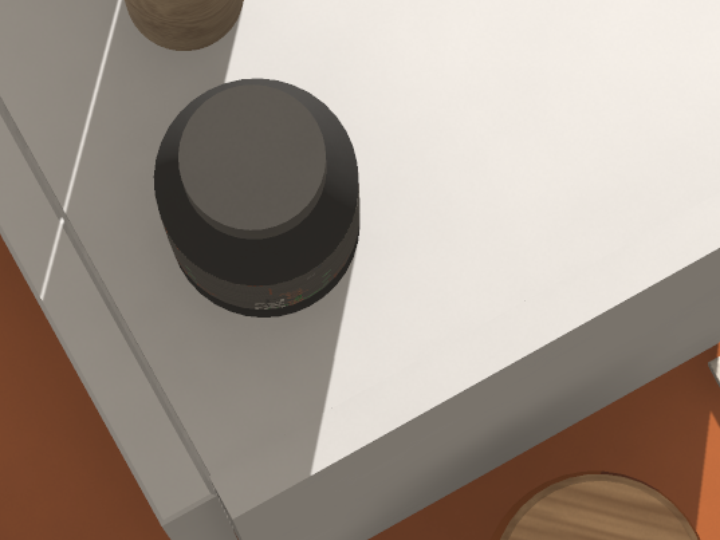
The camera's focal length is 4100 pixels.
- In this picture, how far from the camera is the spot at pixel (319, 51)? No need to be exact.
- About 93 cm
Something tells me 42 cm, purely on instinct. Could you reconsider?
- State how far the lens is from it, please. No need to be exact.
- About 93 cm
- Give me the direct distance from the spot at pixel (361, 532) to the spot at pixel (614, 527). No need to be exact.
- About 11 cm
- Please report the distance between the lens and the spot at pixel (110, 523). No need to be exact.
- About 120 cm
